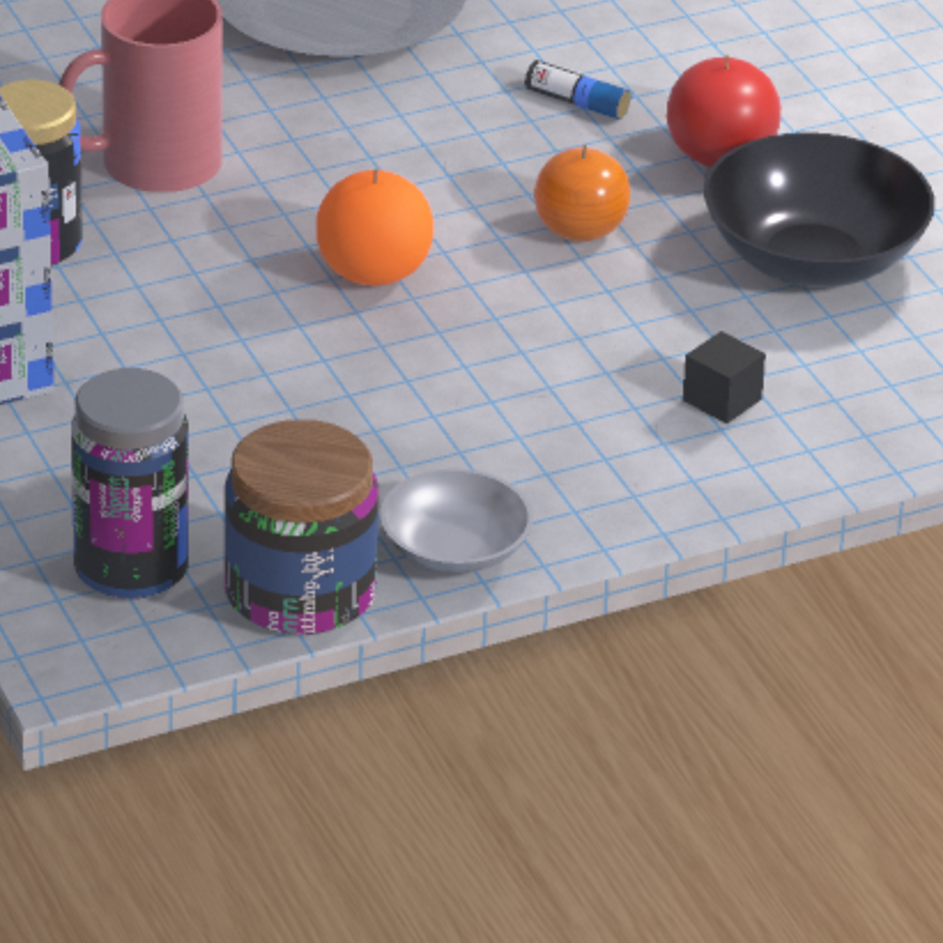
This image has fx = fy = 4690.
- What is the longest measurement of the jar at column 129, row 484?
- I make the jar at column 129, row 484 about 0.13 m.
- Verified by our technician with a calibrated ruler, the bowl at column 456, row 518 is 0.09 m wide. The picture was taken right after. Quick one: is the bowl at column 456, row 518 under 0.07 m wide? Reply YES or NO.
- NO
